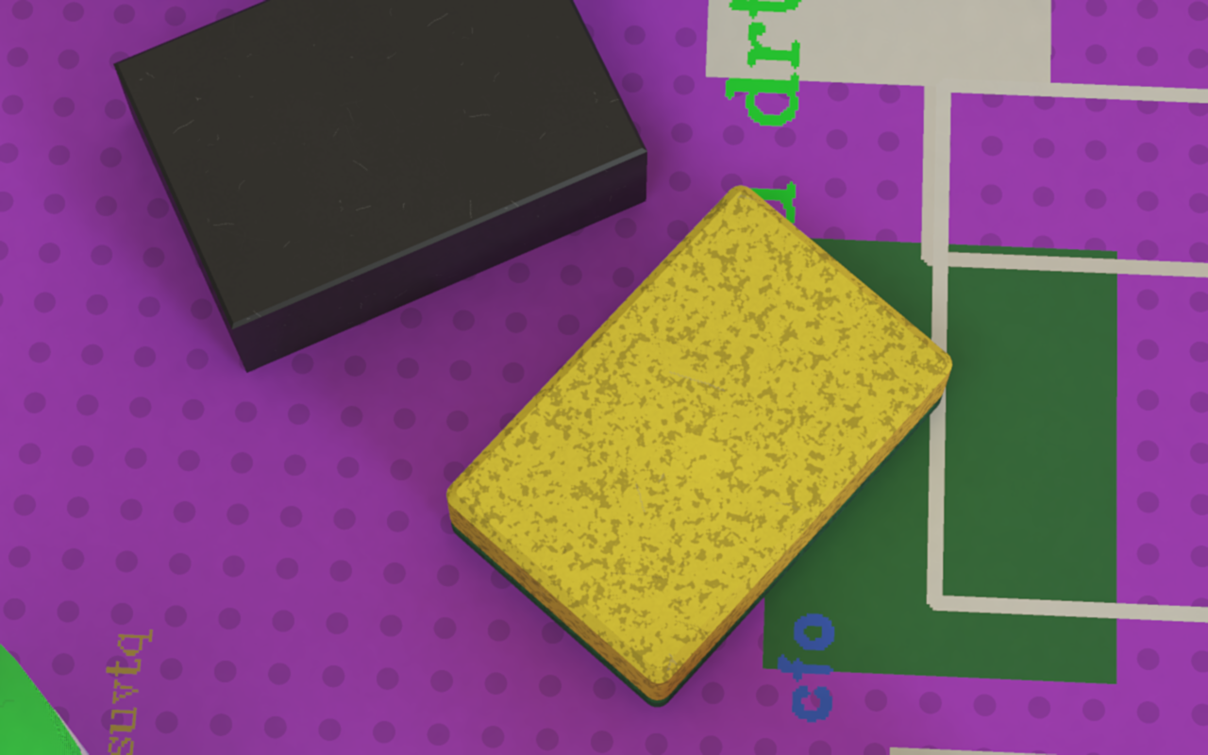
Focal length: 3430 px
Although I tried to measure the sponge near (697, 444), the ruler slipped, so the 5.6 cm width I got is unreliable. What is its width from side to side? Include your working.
Depth: about 66.6 cm
Edge pixels: (588, 340), (811, 544)
Apparent span = sqrt((811 - 588)^2 + (544 - 340)^2) = 302 px
Physical span = depth * apparent span / focal length = 66.6 * 302 / 3430 = 5.9 cm
